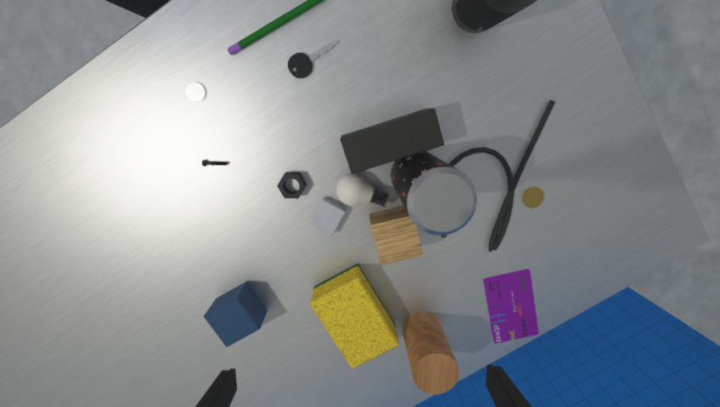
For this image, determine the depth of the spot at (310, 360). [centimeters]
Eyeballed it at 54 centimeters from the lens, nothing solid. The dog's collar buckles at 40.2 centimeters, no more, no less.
Approx. 47.7 centimeters.
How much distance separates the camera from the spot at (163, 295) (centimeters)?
Approx. 45.3 centimeters.
